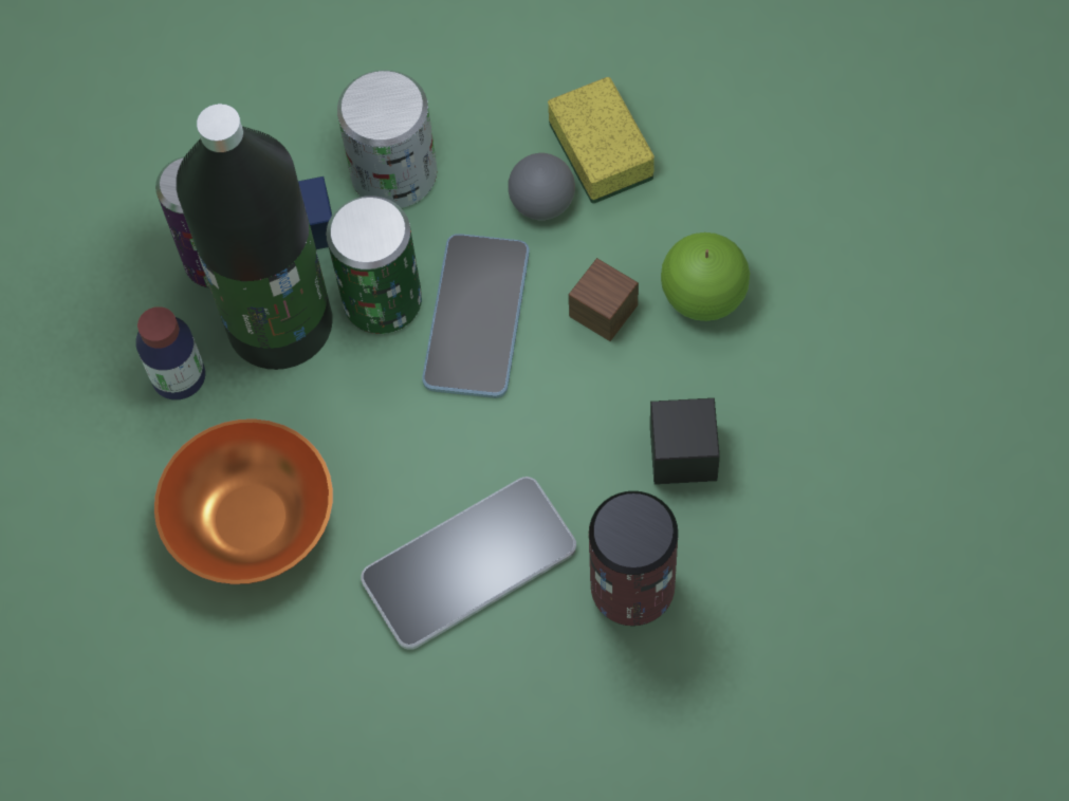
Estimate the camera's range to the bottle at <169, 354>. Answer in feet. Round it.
6
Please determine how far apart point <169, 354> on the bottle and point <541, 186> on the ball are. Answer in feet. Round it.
1
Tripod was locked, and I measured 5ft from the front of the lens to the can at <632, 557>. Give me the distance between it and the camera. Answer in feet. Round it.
5
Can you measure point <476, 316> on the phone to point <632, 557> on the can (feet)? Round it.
1
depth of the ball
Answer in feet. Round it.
6
